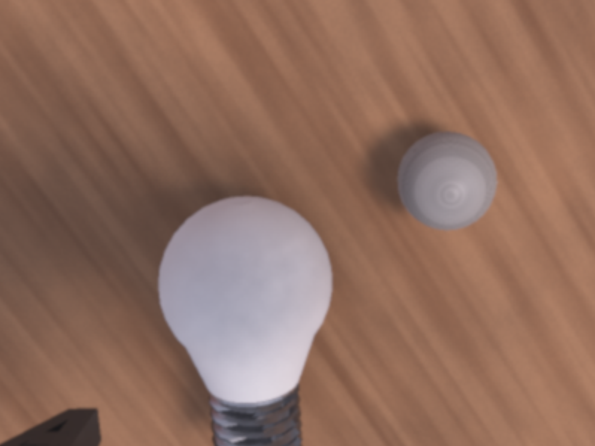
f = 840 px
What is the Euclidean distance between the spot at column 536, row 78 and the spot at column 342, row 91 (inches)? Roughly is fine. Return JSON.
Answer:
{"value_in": 2}
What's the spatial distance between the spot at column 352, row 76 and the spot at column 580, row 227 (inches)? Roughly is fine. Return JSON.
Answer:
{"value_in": 3}
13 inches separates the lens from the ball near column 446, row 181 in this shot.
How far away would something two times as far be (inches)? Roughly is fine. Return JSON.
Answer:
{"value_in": 26}
